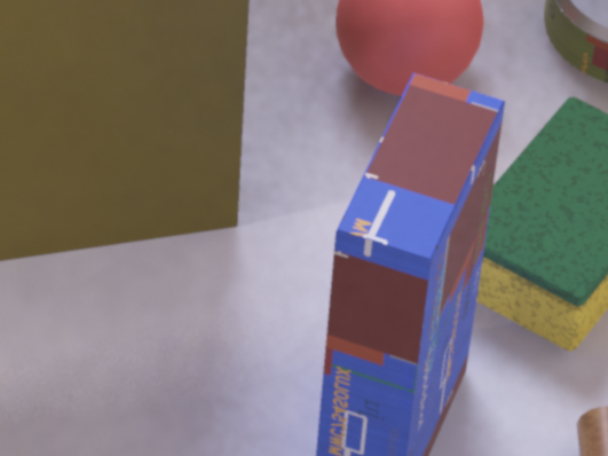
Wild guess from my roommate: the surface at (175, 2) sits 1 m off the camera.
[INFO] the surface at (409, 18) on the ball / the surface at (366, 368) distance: 0.2 m
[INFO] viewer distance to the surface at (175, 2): 1.3 m
